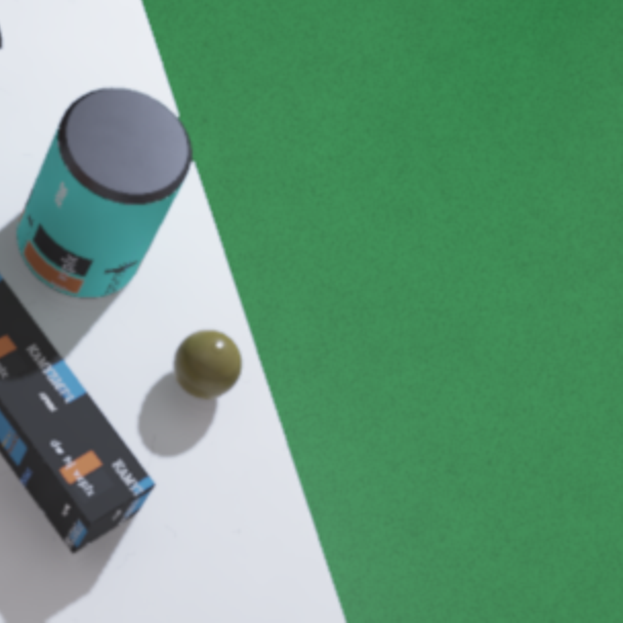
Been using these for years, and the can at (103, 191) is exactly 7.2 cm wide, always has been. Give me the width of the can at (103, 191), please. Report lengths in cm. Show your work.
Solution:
True span ≈ 7.2 cm (your figure)
No estimate is needed, so the answer is 7.2 cm.
